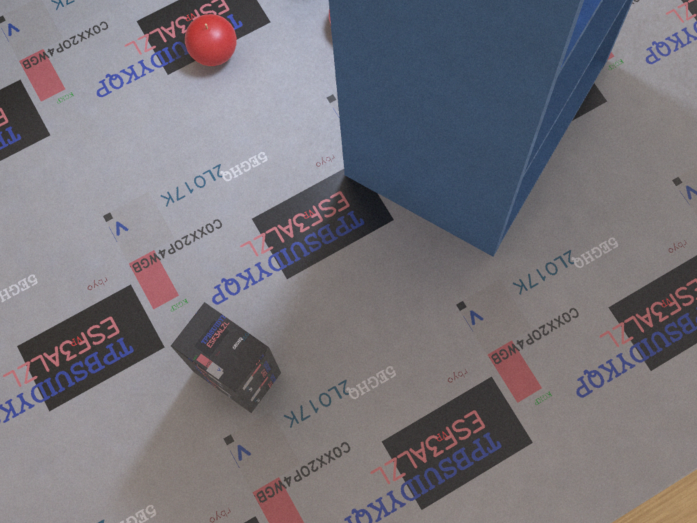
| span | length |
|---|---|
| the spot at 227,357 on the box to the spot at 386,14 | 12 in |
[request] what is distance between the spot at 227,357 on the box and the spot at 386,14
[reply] 12 in
